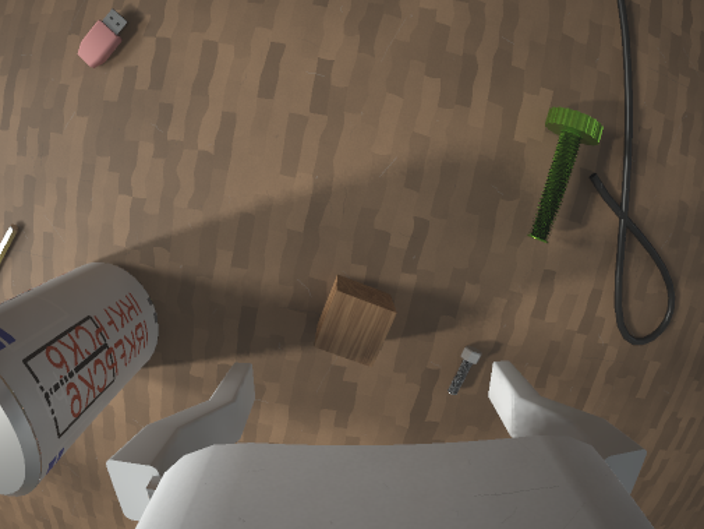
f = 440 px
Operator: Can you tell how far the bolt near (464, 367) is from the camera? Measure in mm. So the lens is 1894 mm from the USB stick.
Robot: about 225 mm
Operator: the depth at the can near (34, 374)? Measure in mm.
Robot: about 118 mm
